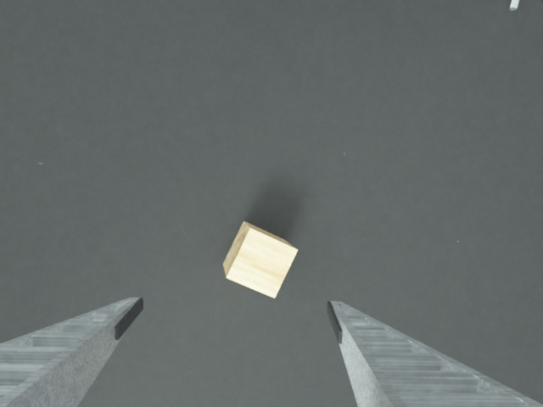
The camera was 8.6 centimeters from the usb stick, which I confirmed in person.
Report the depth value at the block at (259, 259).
It's about 23.7 centimeters away.

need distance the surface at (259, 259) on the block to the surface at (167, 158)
10.3 centimeters

